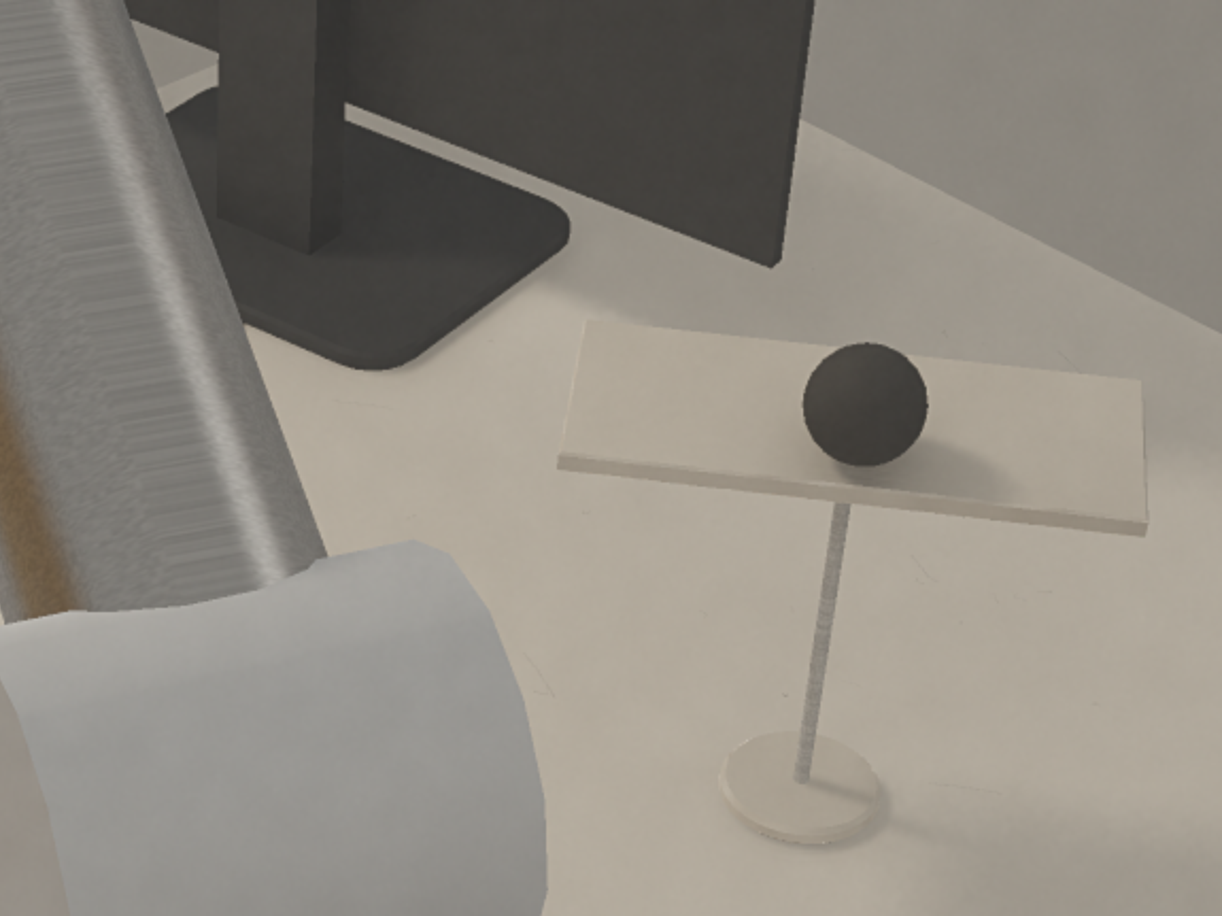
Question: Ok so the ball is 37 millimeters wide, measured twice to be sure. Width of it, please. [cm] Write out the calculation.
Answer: Real span = 3.7 cm, as given
No estimate is needed, so the answer is 3.7 cm.
